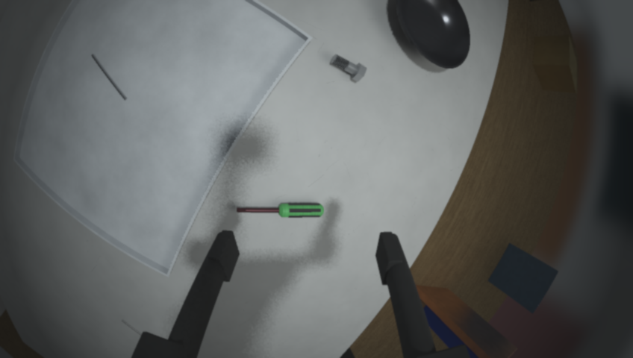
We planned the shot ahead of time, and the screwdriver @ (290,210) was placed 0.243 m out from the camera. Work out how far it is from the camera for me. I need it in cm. 24.3 cm.
